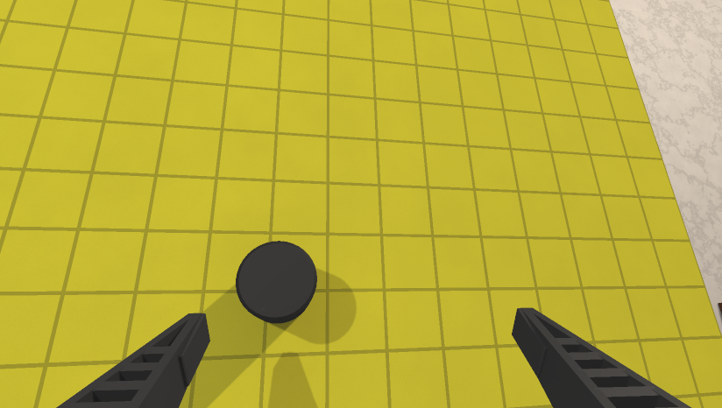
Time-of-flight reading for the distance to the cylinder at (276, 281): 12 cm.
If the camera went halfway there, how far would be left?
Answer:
6 cm
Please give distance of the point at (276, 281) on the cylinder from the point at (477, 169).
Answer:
11.3 cm
